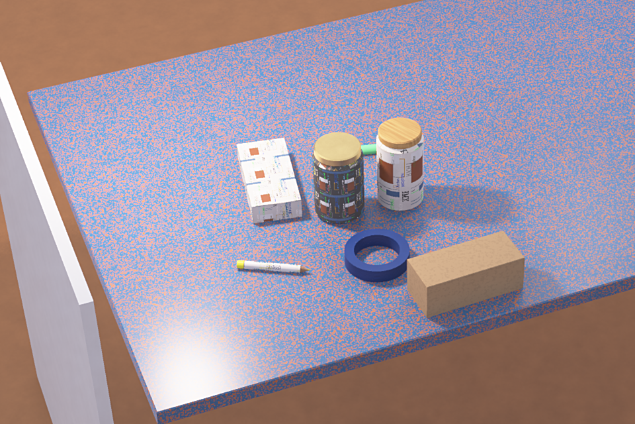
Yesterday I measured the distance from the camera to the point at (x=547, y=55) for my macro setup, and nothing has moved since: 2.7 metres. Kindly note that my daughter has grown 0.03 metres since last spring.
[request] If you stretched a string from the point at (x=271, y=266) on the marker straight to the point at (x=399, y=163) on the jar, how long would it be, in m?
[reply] Roughly 0.24 metres.
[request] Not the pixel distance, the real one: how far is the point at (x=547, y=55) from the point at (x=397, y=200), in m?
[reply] Roughly 0.48 metres.
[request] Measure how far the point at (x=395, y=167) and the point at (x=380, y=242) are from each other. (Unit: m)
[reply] Roughly 0.11 metres.
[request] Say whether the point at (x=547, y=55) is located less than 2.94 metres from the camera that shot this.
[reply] Yes.
